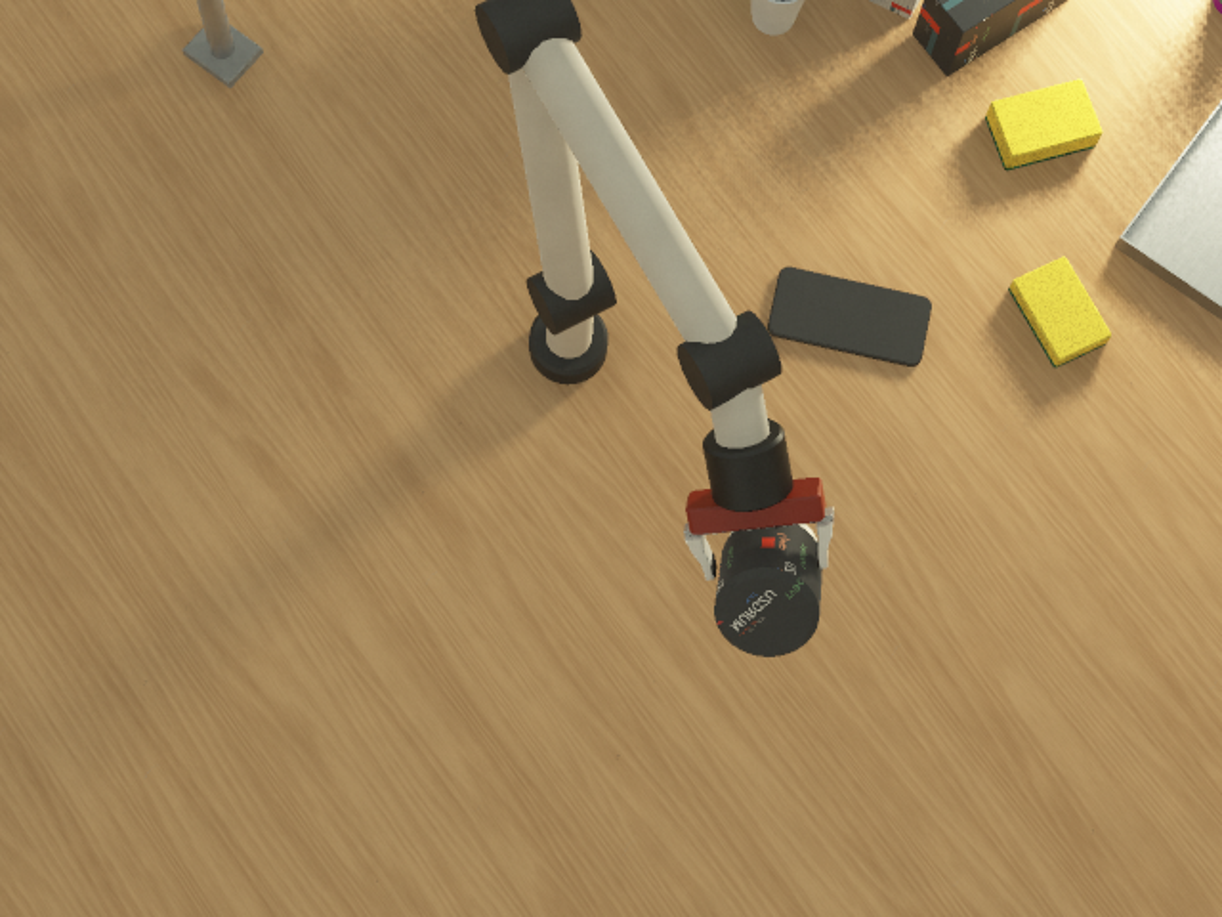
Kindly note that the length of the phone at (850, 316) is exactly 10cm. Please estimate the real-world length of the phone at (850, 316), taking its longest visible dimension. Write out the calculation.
Actual size ≈ 10.0 cm (as stated)
Answer: 10.0 cm
